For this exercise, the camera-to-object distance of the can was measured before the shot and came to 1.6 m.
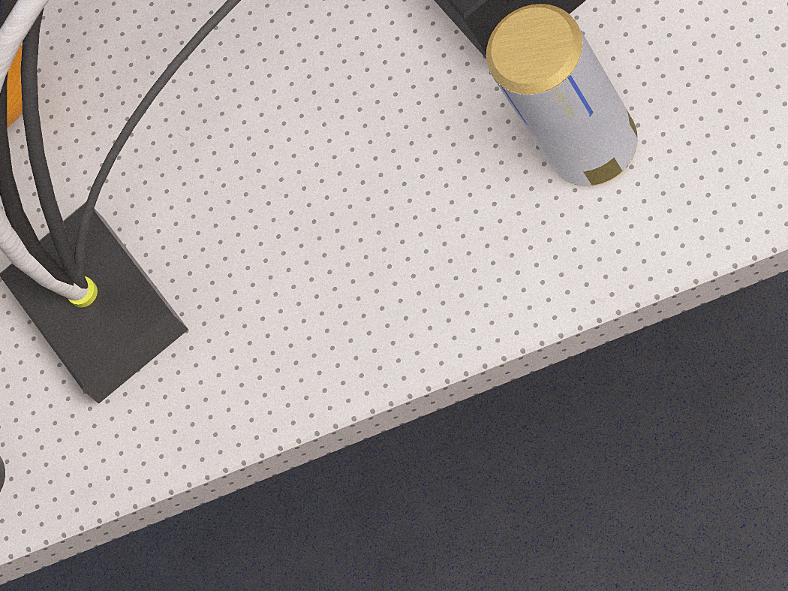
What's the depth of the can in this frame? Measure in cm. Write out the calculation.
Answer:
Depth ~ 160.0 cm (given)
Answer: 160.0 cm
